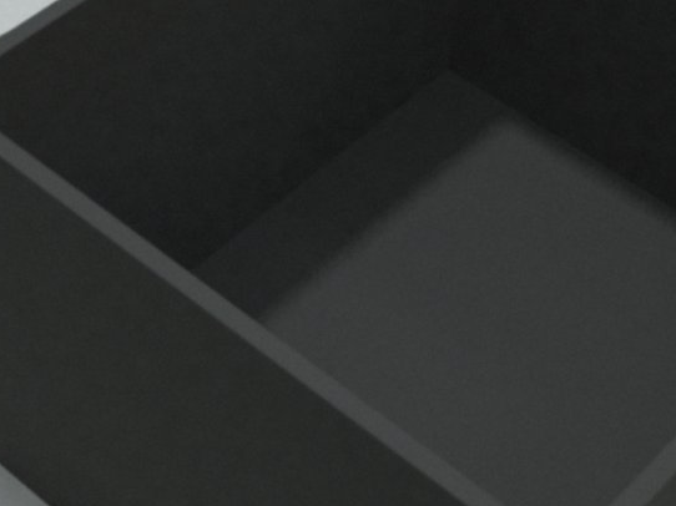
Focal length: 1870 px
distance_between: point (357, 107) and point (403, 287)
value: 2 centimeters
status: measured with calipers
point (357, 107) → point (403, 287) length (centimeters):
2
